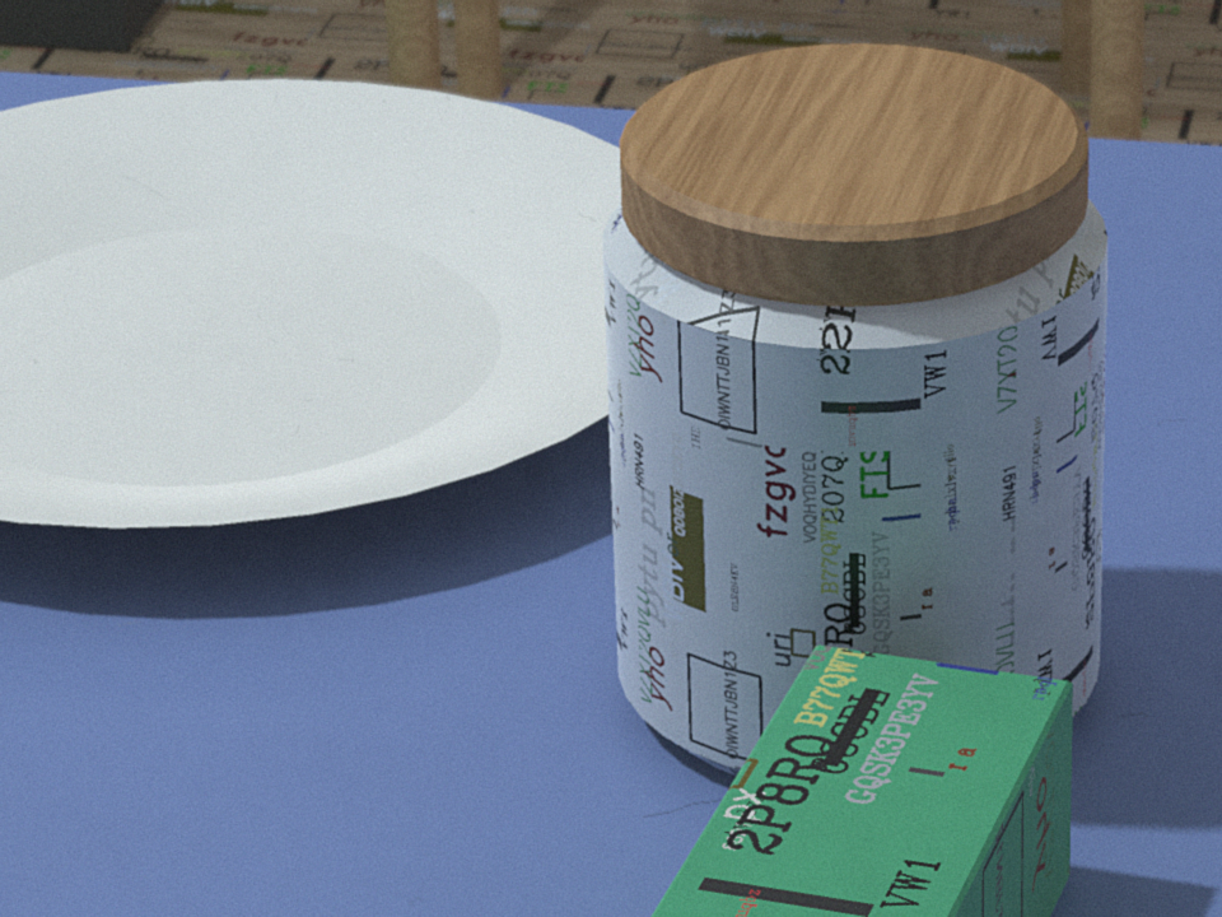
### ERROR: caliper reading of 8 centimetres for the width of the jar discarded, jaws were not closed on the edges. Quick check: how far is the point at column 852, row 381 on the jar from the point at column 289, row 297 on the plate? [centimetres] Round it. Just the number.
25

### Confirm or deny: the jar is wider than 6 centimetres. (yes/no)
yes

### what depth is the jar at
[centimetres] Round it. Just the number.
78

